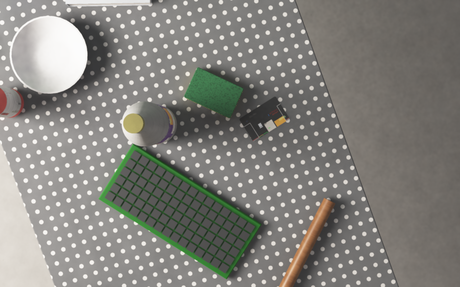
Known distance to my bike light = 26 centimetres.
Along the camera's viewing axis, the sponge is 115 centimetres out.
